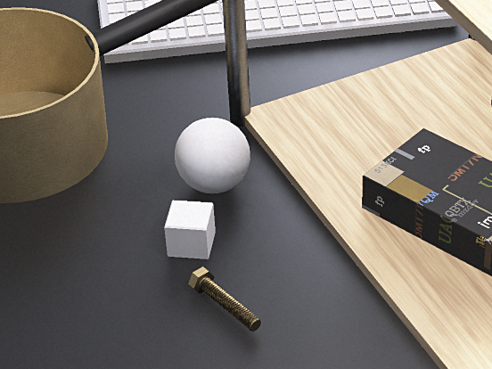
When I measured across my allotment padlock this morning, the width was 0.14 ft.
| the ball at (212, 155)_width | 0.2 ft |
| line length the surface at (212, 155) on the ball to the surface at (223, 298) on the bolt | 0.5 ft |
